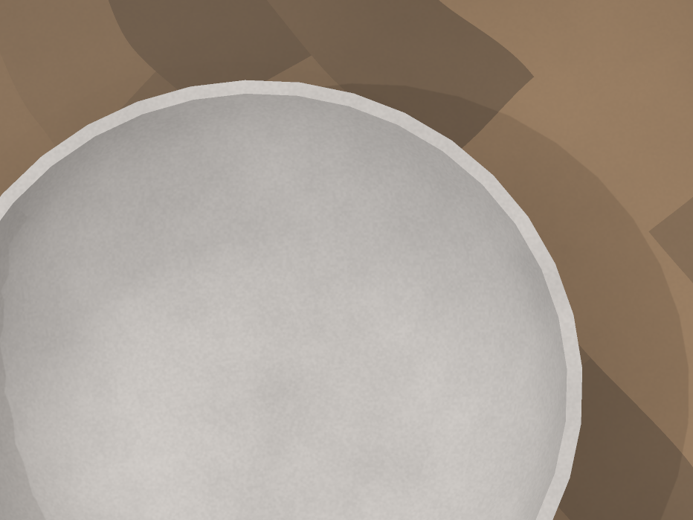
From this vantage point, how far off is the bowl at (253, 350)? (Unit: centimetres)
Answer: 55.4 centimeters.
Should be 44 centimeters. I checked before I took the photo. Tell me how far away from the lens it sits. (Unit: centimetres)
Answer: 44 centimeters.
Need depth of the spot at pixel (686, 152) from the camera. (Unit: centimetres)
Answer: 45.5 centimeters.
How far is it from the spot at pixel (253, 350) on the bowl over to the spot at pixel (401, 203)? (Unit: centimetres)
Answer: 3.4 centimeters.
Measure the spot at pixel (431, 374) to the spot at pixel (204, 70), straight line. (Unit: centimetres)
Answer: 6.9 centimeters.
